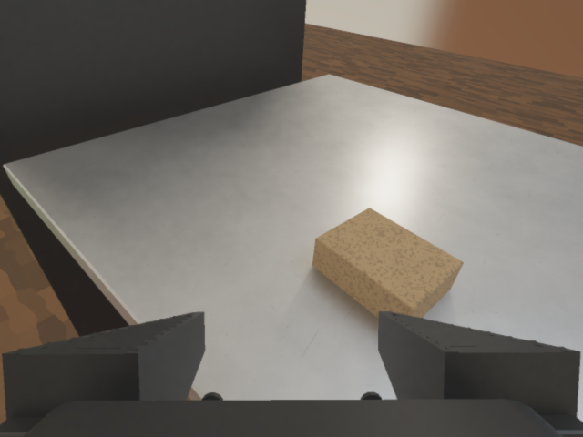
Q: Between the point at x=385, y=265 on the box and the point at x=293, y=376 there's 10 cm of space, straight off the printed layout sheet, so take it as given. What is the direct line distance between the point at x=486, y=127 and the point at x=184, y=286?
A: About 53.6 cm.
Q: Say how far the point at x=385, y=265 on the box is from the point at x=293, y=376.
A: 10 cm.
